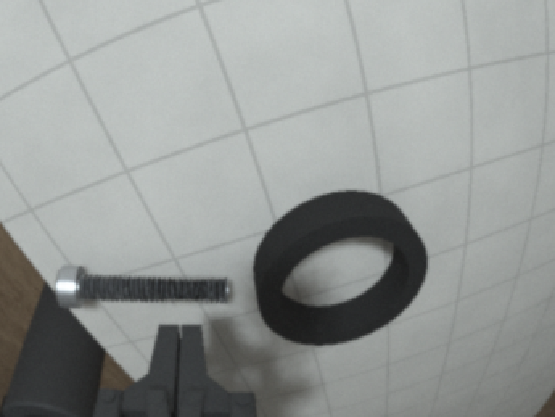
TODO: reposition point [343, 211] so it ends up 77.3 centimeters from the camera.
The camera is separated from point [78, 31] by 13.7 centimeters.
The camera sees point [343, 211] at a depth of 19 centimeters.
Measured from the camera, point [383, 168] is 20.2 centimeters away.
